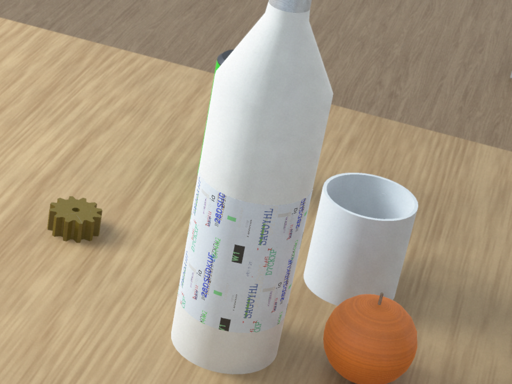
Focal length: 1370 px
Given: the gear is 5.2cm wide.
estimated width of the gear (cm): 5.2
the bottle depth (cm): 112.6
